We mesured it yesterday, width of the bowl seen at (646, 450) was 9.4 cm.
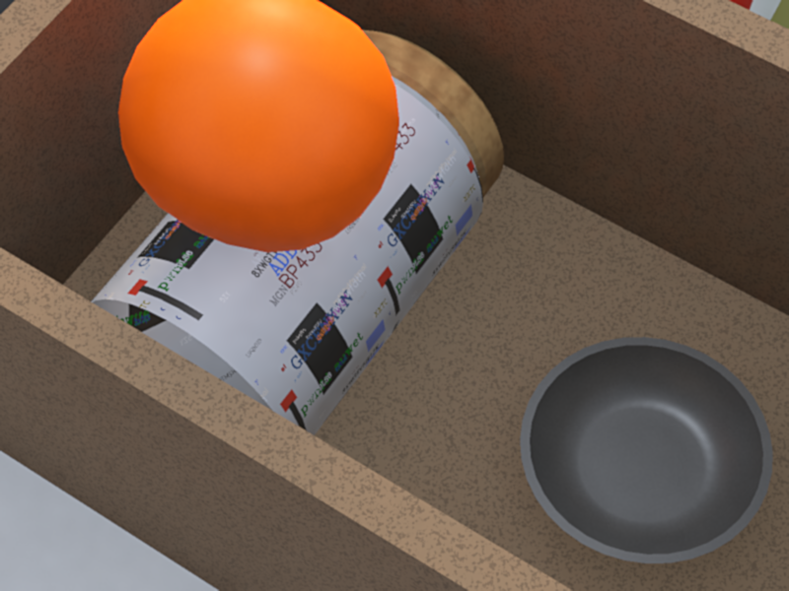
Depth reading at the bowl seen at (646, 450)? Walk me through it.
Physical span = 9.4 cm (as stated)
Edge pixels: (523, 415), (768, 485)
Apparent span = sqrt((768 - 523)^2 + (485 - 415)^2) = 255 px
Focal length ≈ 1830 px
Depth = focal length * physical span / apparent span = 1830 * 9.4 / 255 = 67.5 cm
